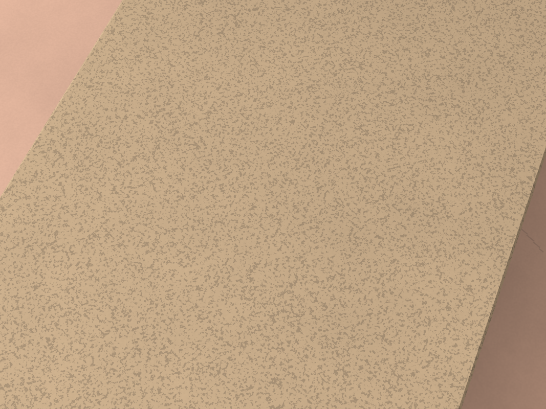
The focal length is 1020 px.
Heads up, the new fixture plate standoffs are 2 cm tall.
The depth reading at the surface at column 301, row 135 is 33.1 cm.
